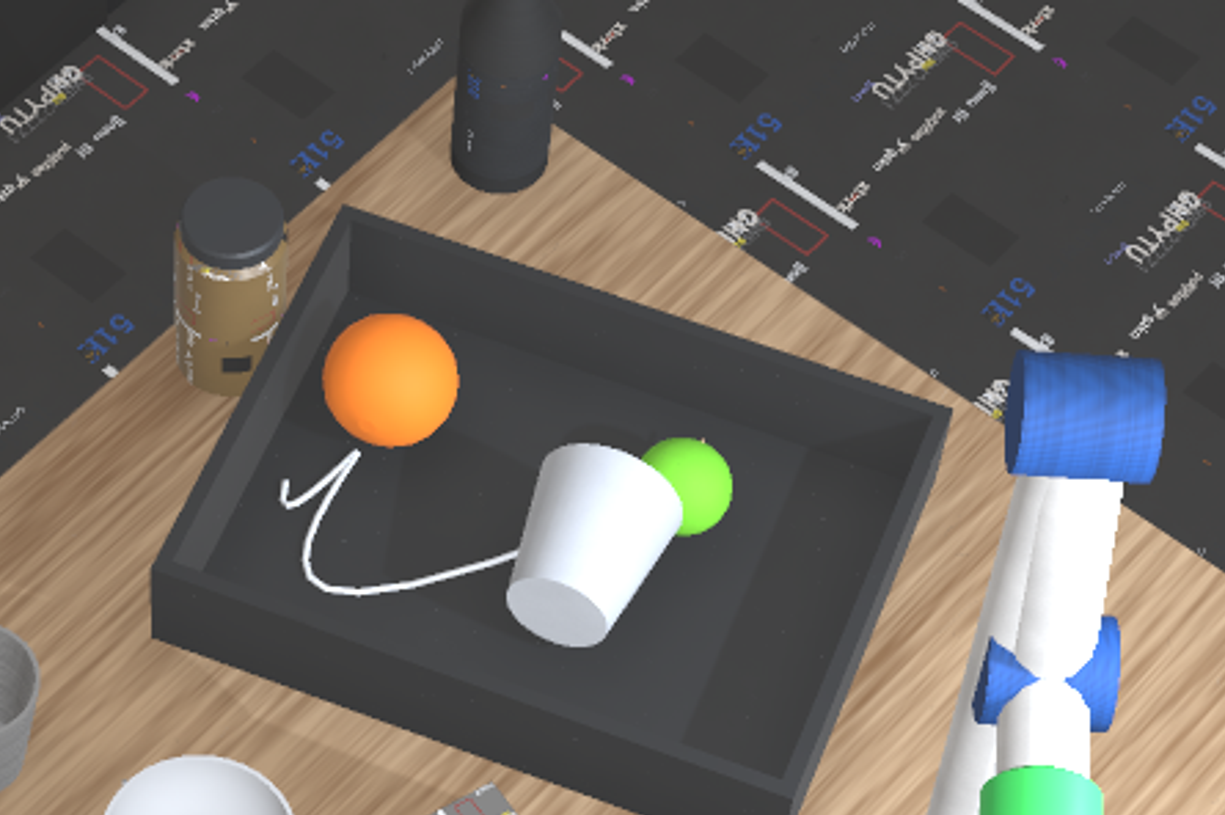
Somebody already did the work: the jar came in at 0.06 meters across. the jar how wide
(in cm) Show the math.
Actual size = 6.0 cm (from the question)
There's nothing to calculate: the width is 6.0 cm.
